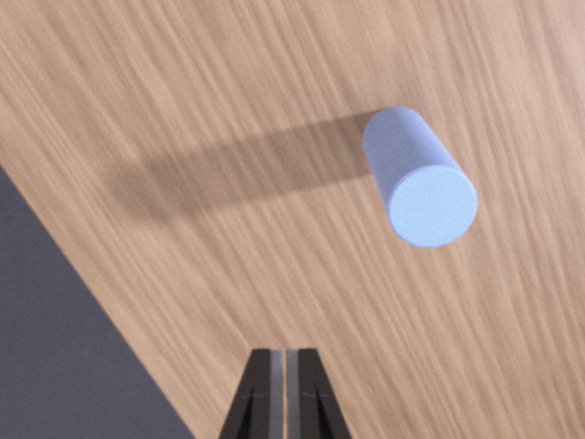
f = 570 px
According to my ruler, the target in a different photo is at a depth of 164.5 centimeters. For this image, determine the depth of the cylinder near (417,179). I'd estimate 20.1 centimeters.
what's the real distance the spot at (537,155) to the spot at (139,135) It comes to 19.8 centimeters.
